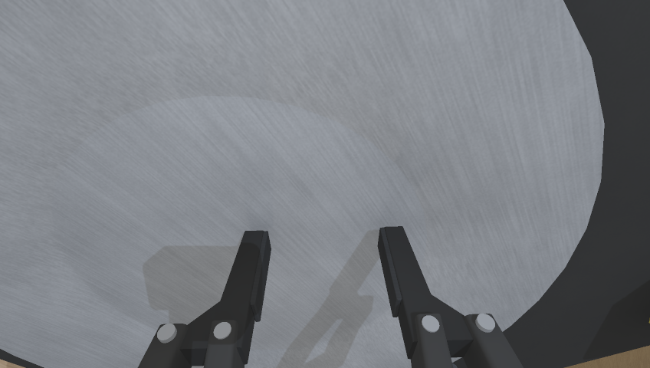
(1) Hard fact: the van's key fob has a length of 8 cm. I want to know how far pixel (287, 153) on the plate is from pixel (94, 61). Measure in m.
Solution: around 0.057 metres
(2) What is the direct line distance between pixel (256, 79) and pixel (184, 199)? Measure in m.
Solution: around 0.055 metres
